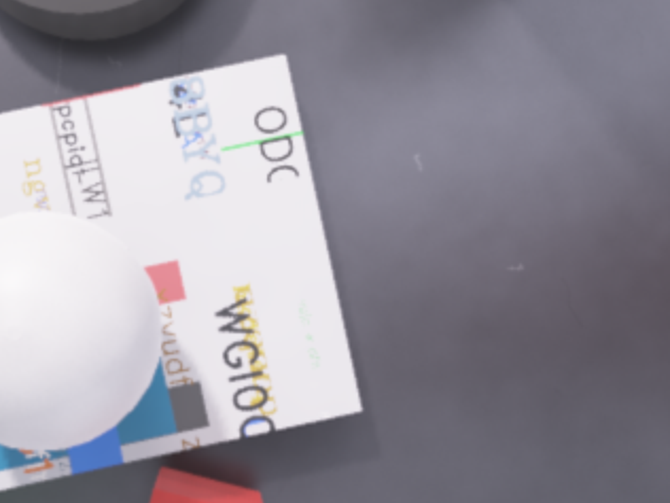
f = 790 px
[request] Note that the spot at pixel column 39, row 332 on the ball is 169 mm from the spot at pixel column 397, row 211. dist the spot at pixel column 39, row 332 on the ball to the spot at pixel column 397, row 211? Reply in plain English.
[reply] Straight line: 169 mm.
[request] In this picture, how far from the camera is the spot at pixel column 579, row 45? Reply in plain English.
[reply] The camera is 358 mm from the spot at pixel column 579, row 45.
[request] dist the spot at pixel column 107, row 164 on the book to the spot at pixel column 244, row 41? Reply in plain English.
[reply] I get 80 mm.
